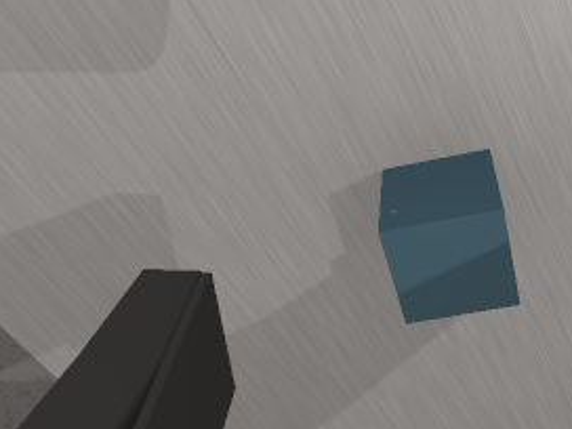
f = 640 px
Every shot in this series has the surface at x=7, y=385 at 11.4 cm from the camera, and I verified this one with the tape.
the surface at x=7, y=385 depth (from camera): 11.4 cm.
